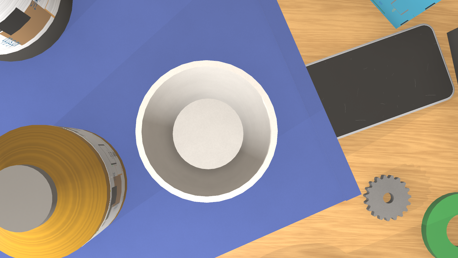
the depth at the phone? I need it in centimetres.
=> 83
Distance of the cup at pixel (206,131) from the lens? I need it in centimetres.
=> 53.7
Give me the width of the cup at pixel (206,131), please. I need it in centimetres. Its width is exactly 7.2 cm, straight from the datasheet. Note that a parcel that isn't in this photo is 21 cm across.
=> 7.2
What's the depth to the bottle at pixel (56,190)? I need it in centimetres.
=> 42.5
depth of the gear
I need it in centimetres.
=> 84.9
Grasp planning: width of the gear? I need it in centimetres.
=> 4.3
